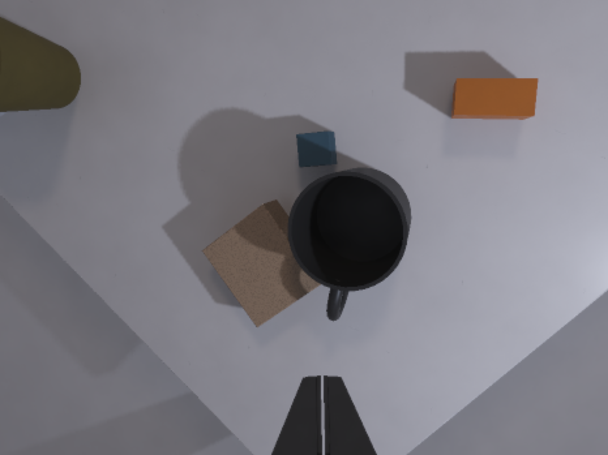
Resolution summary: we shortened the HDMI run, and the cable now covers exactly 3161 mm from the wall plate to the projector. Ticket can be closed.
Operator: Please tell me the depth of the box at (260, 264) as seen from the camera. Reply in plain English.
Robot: The depth of the box at (260, 264) is 421 mm.
